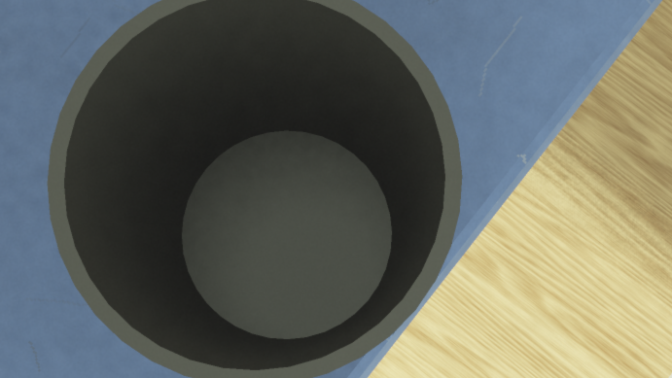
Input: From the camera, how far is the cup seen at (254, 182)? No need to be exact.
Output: 44 centimeters
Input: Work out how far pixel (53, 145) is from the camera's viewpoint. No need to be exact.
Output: 36 centimeters
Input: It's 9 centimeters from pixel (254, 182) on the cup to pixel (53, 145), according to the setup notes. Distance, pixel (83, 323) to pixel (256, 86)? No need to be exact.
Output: 7 centimeters
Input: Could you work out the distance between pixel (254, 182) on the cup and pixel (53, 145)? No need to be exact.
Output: 9 centimeters
